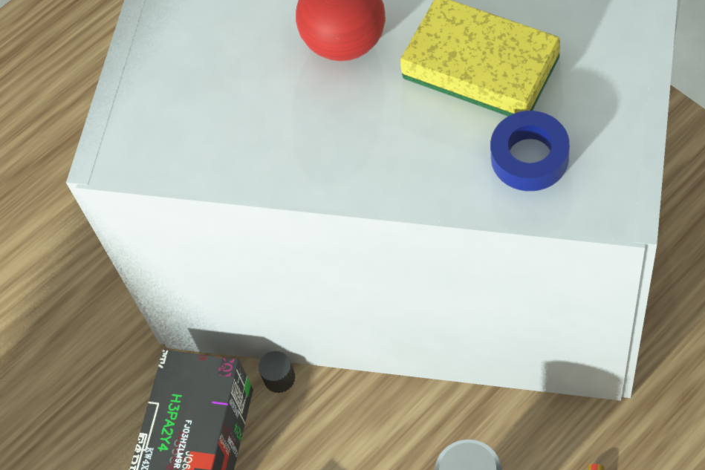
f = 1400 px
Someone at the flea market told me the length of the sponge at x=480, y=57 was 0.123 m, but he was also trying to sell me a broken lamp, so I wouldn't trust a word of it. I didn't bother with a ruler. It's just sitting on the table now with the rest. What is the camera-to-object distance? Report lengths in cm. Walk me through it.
True size ≈ 10.8 cm
Edge pixels: (414, 34), (547, 81)
Apparent size = sqrt((547 - 414)^2 + (81 - 34)^2) = 141 px
Distance from the camera = focal length * true size / apparent size = 1400 * 10.8 / 141 = 107.2 cm
